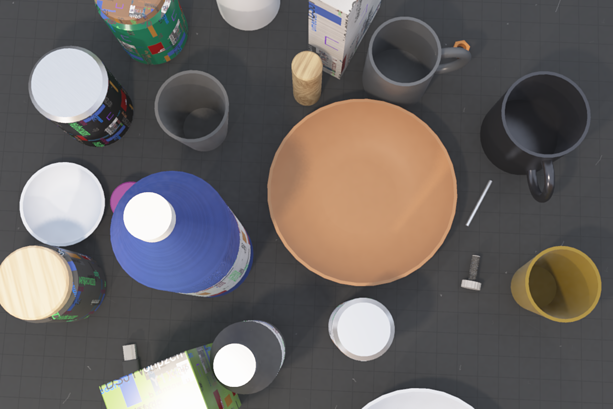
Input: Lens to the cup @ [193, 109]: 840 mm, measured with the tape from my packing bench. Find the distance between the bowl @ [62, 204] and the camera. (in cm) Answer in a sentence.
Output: The depth is 82.7 centimetres.
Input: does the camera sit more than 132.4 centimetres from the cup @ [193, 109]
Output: No.
